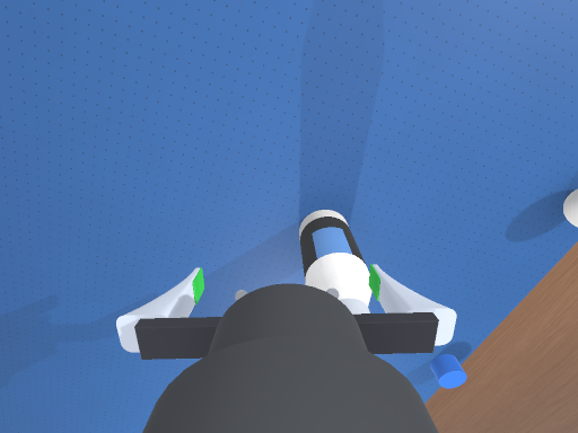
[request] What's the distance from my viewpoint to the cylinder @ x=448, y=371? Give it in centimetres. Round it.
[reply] Approx. 36 cm
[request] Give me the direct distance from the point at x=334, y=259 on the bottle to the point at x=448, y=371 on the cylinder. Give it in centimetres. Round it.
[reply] Approx. 28 cm
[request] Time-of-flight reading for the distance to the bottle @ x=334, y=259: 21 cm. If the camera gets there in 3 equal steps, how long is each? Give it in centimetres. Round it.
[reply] 7 cm
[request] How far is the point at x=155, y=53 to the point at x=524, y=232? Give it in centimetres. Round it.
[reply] Approx. 39 cm
